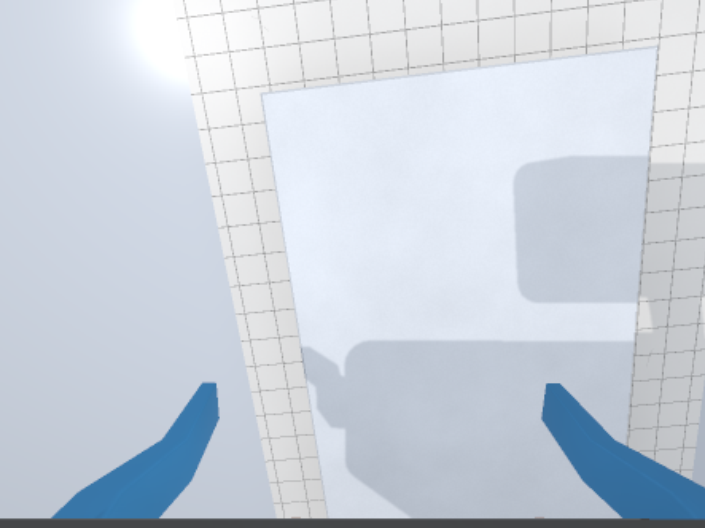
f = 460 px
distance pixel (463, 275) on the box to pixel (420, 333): 3 cm
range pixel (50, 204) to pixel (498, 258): 19 cm
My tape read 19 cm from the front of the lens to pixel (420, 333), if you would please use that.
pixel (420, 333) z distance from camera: 19 cm
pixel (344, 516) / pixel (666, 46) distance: 24 cm
